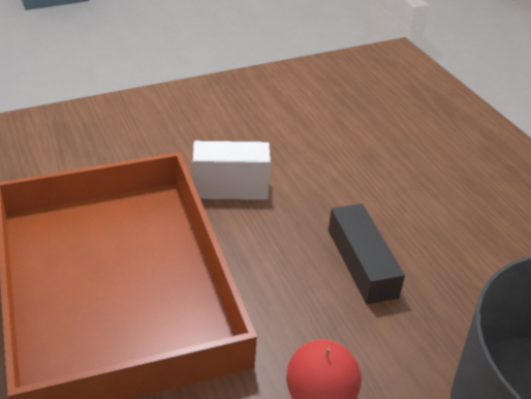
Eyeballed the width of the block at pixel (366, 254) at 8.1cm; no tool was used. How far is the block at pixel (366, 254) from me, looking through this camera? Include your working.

True size ≈ 4.7 cm
Opposite edges: (345, 263), (385, 243)
Size in the image = √((385 - 345)² + (263 - 243)²) = 45 px
Focal length ≈ 700 px
Distance from the camera = focal length × true size / size in the image = 700 × 4.7 / 45 = 73.1 cm
